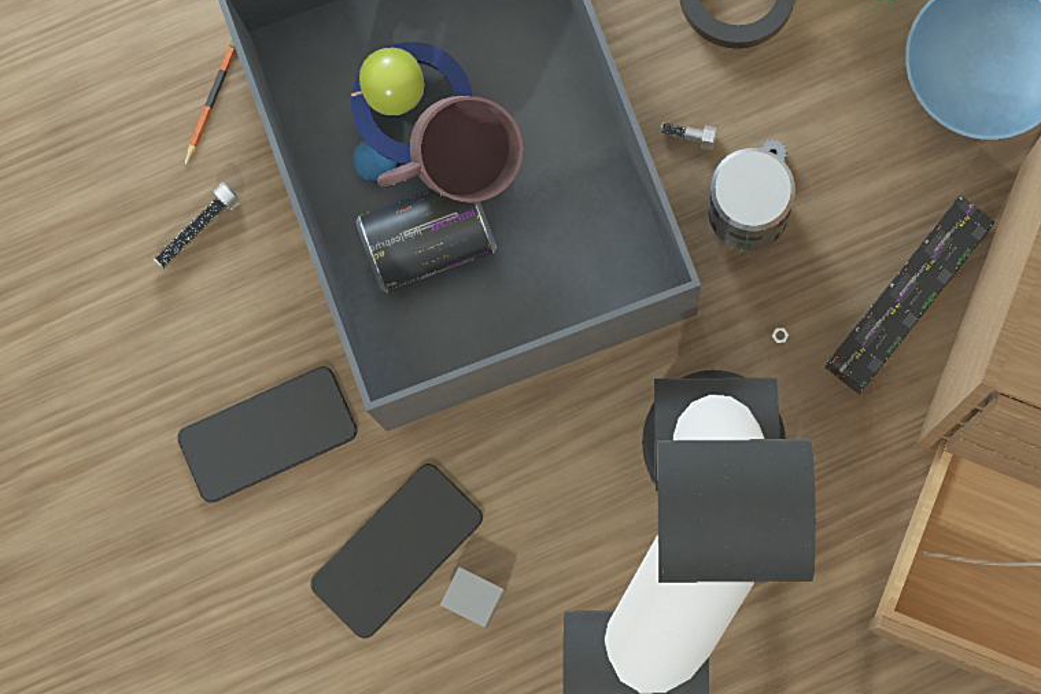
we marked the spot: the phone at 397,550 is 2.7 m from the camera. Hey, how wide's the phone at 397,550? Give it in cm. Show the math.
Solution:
Distance from the camera ≈ 270.0 cm, as given
Opposite edges: (366, 521), (426, 580)
Size in pixels = √((426 - 366)² + (580 - 521)²) = 84 px
Focal length ≈ 2580 px
Physical size = distance from the camera × size in pixels / focal length = 270.0 × 84 / 2580 = 8.8 cm
